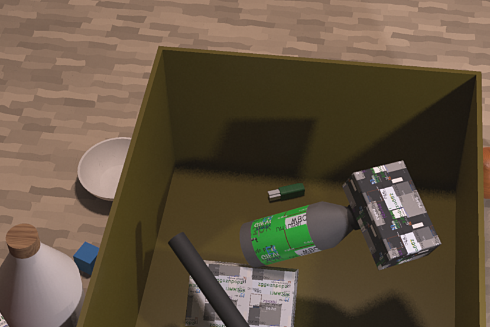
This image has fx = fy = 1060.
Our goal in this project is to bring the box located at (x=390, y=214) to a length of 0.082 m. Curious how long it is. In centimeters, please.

The span of the box located at (x=390, y=214) along its longest direction is 11 cm.

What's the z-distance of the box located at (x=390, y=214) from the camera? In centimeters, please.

The range from the camera to the box located at (x=390, y=214) is 115.4 cm.

